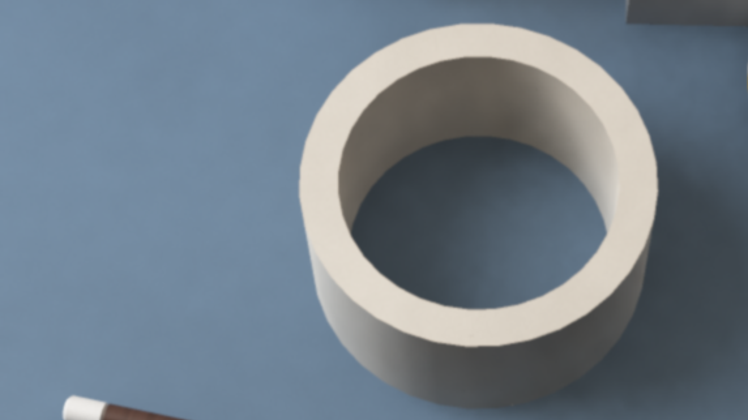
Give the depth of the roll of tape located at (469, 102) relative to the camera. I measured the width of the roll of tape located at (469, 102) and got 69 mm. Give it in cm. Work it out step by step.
Actual size ≈ 6.9 cm, as given
Endpoints: (303, 215), (653, 215)
Apparent size = 653 - 303 = 350 px
Focal length ≈ 2170 px
Depth = focal length * actual size / apparent size = 2170 * 6.9 / 350 = 42.8 cm
